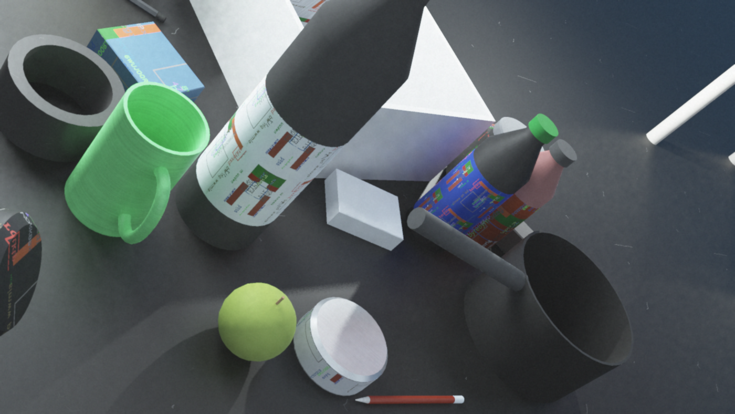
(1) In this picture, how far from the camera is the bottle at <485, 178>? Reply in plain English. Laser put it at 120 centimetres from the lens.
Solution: In camera coordinates, the bottle at <485, 178> has a depth of 120 centimetres.
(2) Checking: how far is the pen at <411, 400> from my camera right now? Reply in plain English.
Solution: The pen at <411, 400> has a depth from the camera of 106 centimetres.
